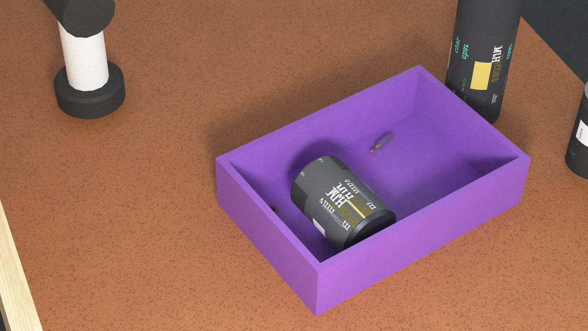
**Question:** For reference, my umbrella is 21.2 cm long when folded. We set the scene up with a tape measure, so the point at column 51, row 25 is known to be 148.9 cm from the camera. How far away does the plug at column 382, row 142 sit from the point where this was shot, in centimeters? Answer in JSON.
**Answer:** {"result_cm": 132.1}

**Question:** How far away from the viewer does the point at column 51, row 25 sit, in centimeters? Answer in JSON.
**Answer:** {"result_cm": 148.9}

